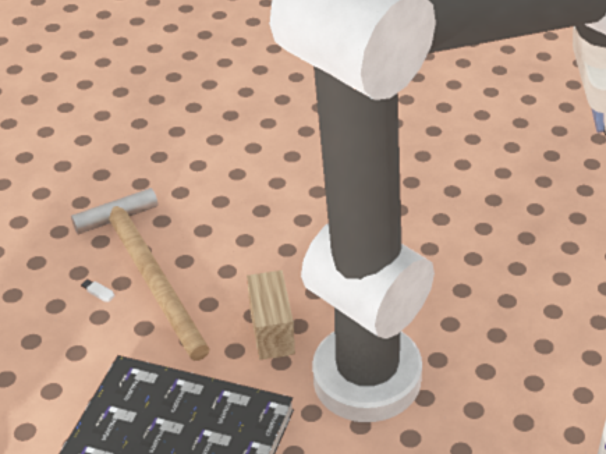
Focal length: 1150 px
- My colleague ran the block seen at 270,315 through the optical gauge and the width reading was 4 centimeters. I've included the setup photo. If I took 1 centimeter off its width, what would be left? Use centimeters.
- 3 centimeters
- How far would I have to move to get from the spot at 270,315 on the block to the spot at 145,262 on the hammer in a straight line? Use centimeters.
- 19 centimeters
